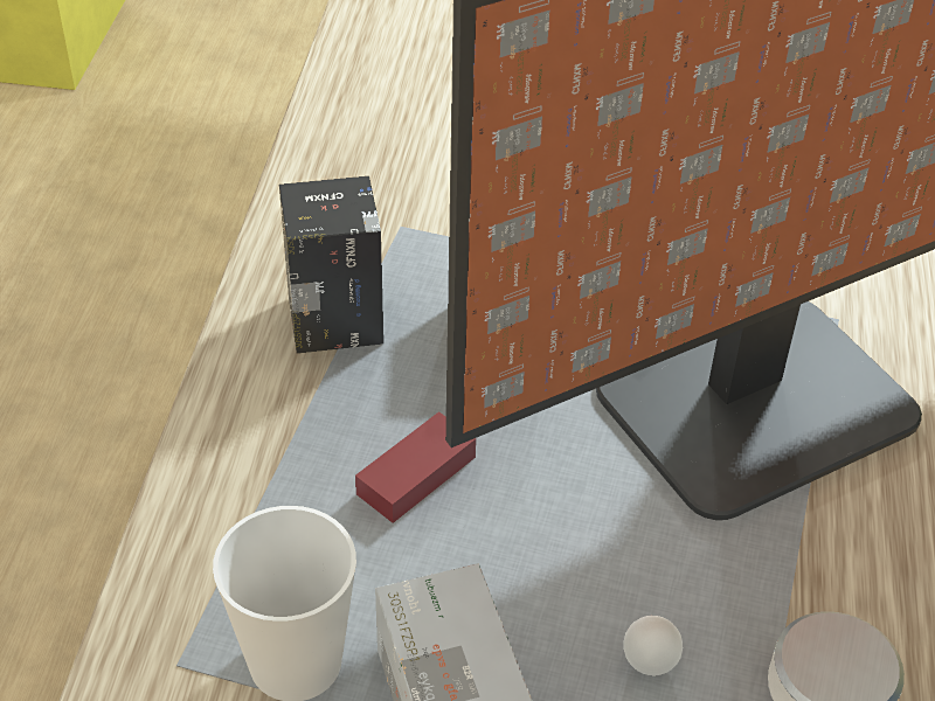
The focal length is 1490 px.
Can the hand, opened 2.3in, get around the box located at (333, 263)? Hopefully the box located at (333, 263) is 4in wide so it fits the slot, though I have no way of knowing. nope
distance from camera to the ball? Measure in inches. about 38.8in
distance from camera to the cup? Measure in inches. about 39.5in
